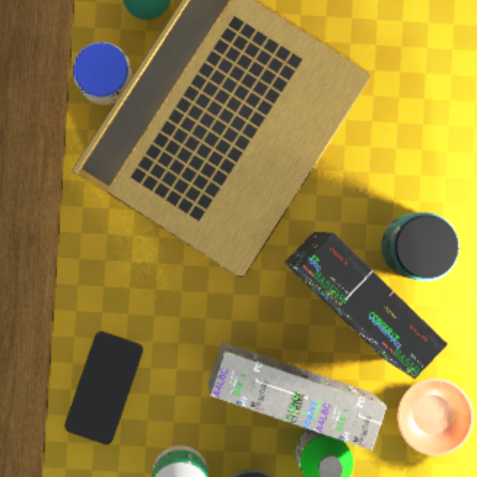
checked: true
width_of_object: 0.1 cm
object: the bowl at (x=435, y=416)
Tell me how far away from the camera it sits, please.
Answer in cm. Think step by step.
0.1 cm can't be right, so I'll go by the picture.
Actual size ≈ 9.9 cm
Edges: (398, 416), (473, 416)
Apparent size = 473 - 398 = 75 px
Focal length ≈ 1500 px
Distance from the camera = focal length × actual size / apparent size = 1500 × 9.9 / 75 = 198.0 cm
